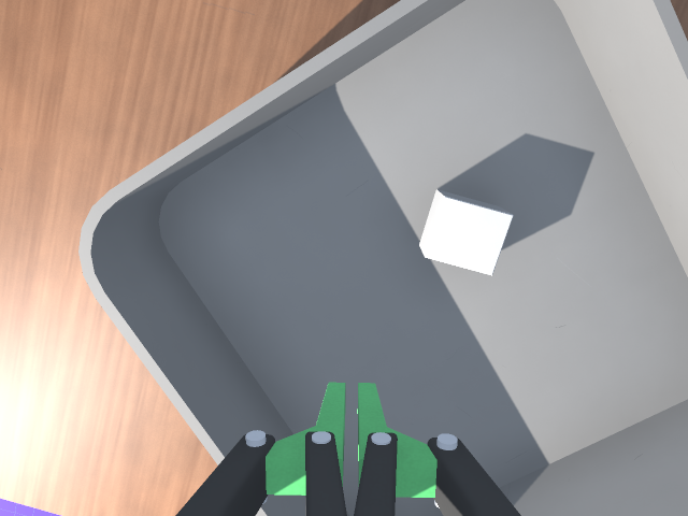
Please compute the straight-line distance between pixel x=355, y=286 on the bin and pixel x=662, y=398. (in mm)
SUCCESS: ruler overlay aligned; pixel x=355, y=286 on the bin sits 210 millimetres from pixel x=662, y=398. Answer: 210
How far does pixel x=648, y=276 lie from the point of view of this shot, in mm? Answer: 317
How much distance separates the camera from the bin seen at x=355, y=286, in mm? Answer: 326
